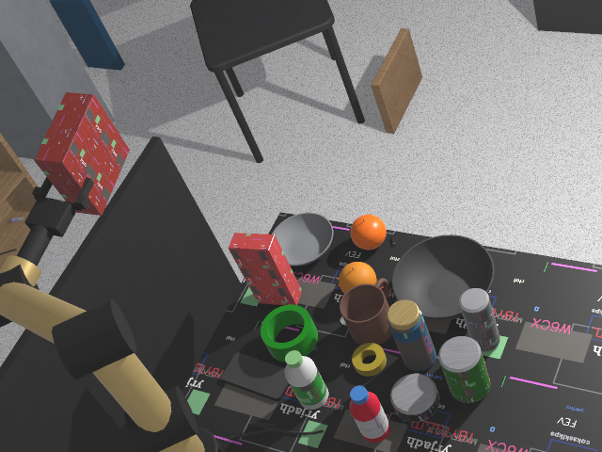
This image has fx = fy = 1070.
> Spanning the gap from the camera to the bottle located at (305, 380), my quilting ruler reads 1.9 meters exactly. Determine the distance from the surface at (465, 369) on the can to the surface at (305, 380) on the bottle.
0.29 meters.
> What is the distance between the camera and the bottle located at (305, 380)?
1.9 meters.
